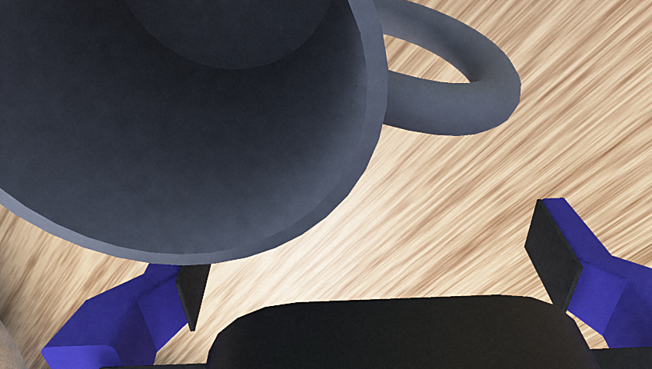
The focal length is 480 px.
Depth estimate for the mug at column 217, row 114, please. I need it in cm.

13.3cm.

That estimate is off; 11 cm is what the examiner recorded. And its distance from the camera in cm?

11cm.

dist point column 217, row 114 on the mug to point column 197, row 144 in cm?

1.3cm.

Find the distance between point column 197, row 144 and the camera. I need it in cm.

10cm.

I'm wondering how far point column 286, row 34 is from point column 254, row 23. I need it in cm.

0.8cm.

